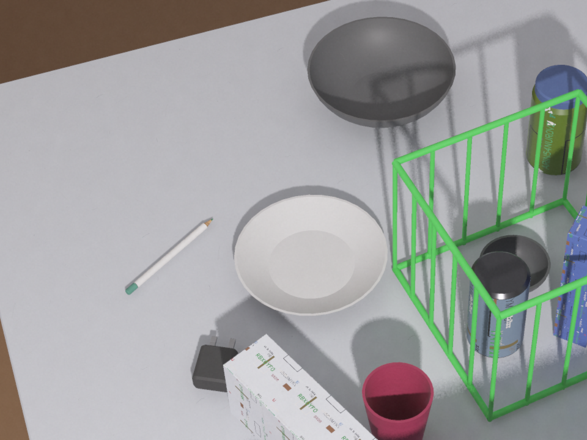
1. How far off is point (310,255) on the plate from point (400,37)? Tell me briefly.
Roughly 0.37 m in a straight line.
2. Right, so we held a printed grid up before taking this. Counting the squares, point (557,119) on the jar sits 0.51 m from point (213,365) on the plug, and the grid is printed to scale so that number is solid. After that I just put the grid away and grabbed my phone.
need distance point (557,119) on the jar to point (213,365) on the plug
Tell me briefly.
I'll go with the given 0.51 m.
